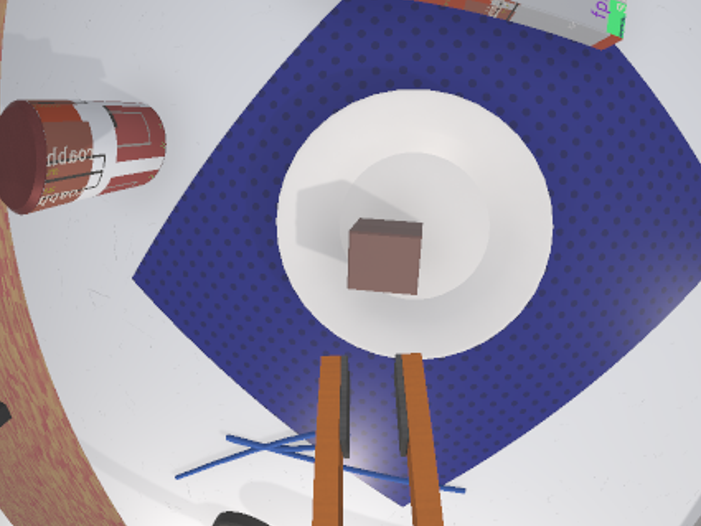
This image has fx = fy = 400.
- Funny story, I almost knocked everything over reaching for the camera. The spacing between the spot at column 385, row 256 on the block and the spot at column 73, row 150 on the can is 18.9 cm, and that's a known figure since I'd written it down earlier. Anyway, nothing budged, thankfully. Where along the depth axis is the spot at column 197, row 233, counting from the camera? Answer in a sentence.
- That's 28.7 cm.
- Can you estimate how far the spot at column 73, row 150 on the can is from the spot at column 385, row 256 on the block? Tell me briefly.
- 18.9 cm
